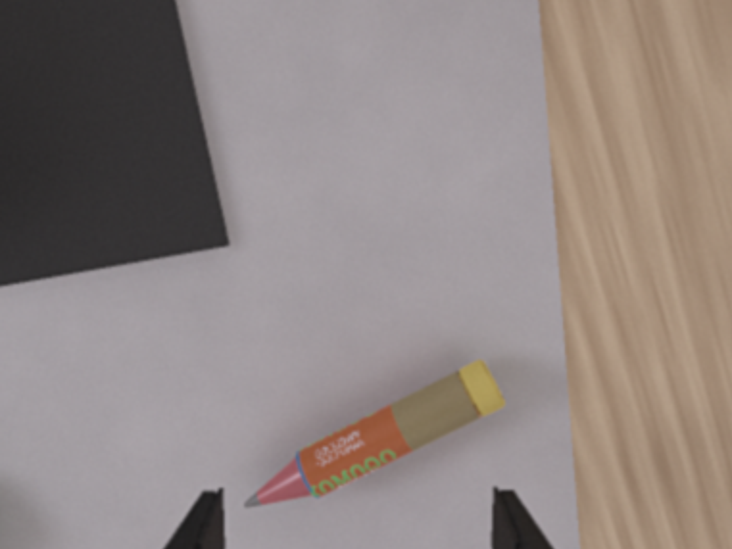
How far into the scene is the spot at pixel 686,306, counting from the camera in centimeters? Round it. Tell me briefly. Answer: Roughly 23 cm.
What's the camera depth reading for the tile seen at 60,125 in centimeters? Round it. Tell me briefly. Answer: Around 22 cm.
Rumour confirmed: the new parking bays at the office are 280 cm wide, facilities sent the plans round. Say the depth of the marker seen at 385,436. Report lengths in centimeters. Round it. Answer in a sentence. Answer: The camera is 22 cm from the marker seen at 385,436.
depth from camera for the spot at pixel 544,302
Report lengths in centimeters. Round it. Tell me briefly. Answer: 23 cm.
